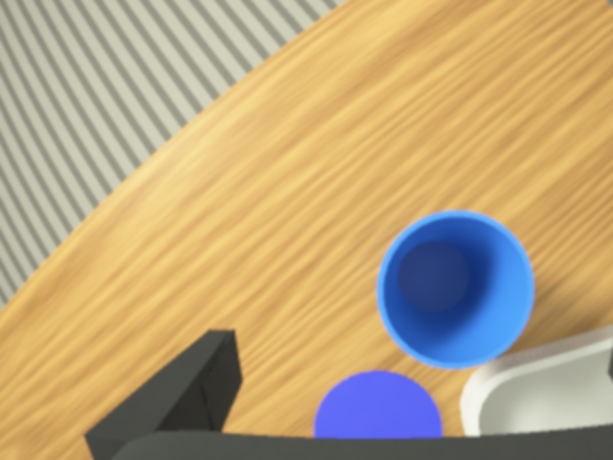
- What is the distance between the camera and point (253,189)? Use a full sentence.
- The distance between the lens and point (253,189) is 37 centimeters.
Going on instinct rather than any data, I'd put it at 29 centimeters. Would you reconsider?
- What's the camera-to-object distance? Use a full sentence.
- Point (253,189) sits 37 centimeters from the camera.
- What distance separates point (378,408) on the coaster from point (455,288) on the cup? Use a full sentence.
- The distance from point (378,408) on the coaster to point (455,288) on the cup is 10 centimeters.
